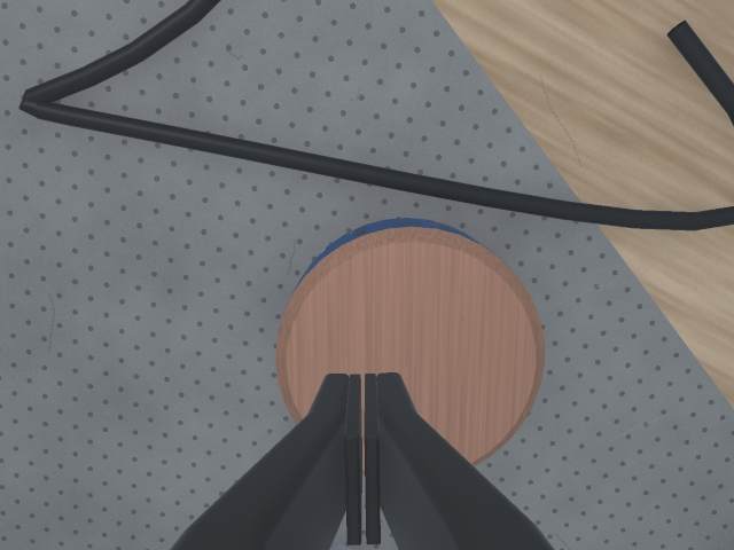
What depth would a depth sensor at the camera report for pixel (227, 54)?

19 centimeters or so.

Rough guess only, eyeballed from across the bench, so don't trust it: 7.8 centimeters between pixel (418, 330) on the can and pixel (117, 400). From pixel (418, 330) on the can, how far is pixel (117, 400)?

Just about 12.2 centimeters.

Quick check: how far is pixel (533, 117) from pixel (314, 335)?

About 10.5 centimeters apart.

